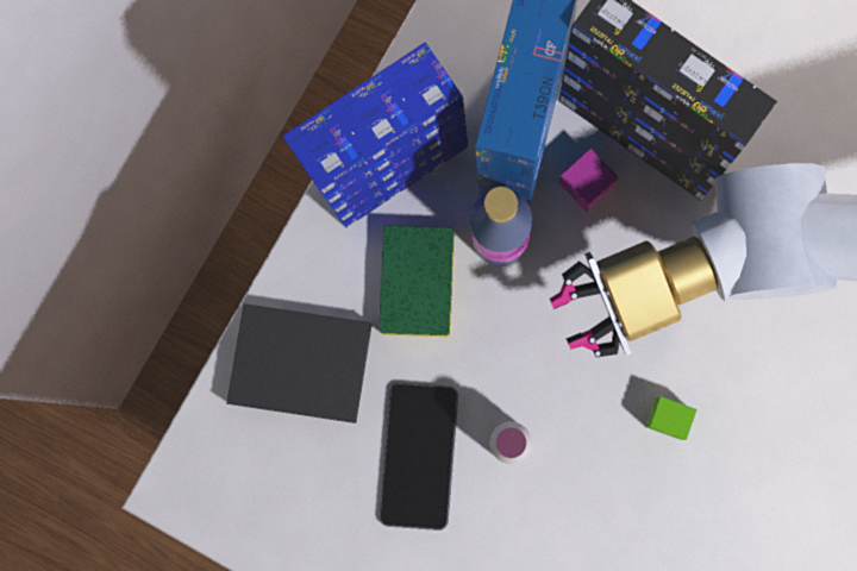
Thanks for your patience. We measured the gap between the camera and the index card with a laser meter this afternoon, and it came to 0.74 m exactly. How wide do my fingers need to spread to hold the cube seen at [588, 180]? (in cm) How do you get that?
Depth: about 152.4 cm
Endpoints: (571, 194), (605, 164)
Size in pixels = sqrt((605 - 571)^2 + (194 - 164)^2) = 45 px
Focal length: about 1470 px
Real size = depth * size in pixels / focal length = 152.4 * 45 / 1470 = 4.7 cm
